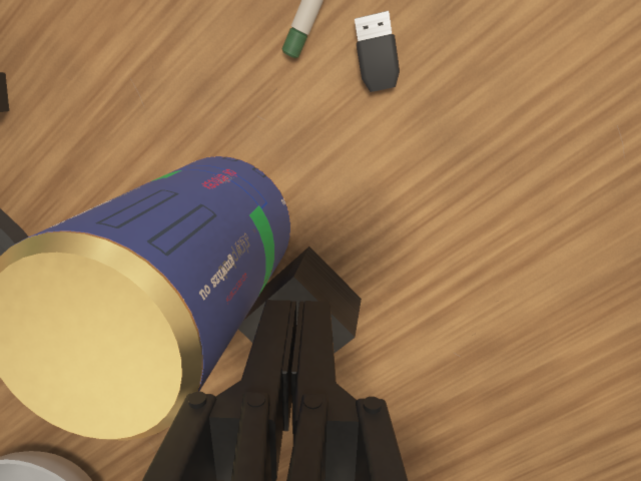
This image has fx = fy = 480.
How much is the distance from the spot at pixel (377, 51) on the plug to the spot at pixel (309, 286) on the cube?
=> 103 millimetres
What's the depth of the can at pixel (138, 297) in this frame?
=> 122 millimetres
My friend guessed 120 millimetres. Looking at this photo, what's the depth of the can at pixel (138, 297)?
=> 122 millimetres
